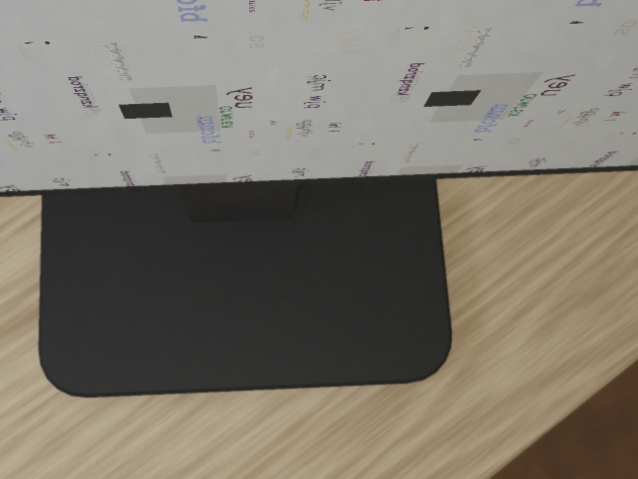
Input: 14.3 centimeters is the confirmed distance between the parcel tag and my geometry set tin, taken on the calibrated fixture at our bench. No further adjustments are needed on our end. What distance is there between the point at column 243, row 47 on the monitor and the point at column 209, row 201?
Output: 20.4 centimeters
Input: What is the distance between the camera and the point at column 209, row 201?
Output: 41 centimeters
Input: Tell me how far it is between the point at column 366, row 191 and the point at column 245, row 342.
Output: 10.6 centimeters
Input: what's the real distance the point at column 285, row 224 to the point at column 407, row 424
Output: 12.3 centimeters
